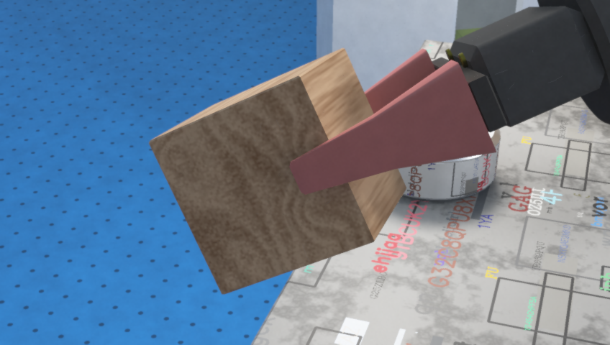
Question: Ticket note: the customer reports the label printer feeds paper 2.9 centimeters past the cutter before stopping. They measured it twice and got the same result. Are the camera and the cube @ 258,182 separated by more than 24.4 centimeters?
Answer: yes

